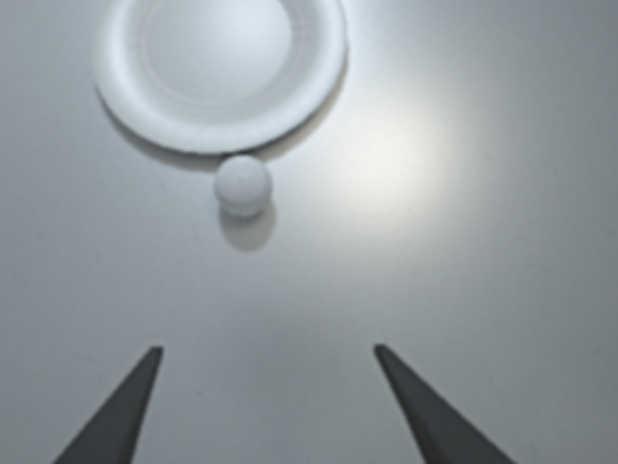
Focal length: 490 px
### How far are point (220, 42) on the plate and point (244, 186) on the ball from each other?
roughly 131 millimetres

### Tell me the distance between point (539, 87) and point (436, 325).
roughly 212 millimetres

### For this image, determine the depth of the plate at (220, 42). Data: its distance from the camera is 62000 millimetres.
It looks closer to 353 millimetres, so I'd double-check that 62000 millimetres.

